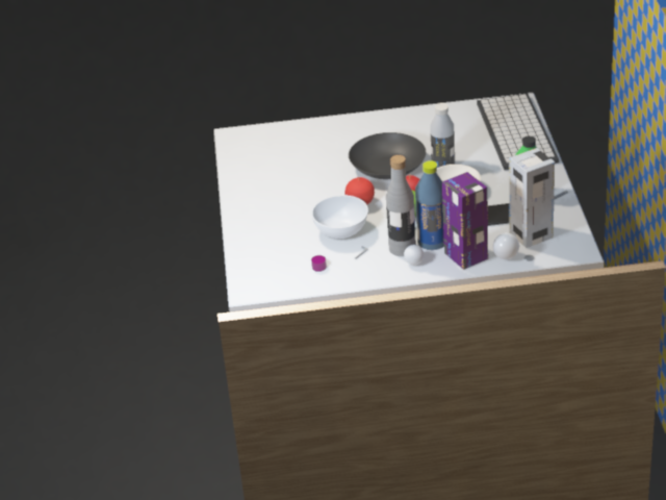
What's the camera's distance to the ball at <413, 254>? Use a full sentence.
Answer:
In camera coordinates, the ball at <413, 254> has a depth of 10.7 feet.
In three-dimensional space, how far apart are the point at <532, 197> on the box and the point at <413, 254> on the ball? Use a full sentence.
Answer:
As the crow flies, the point at <532, 197> on the box to the point at <413, 254> on the ball is 0.9 feet.
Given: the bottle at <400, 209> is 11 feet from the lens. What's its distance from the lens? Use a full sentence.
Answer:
Measured from the camera, the bottle at <400, 209> is 11 feet away.
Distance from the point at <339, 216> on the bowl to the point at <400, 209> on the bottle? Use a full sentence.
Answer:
The Euclidean distance from the point at <400, 209> on the bottle to the point at <339, 216> on the bowl measures 0.8 feet.
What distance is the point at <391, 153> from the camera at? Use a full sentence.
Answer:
In camera coordinates, the point at <391, 153> has a depth of 12.3 feet.
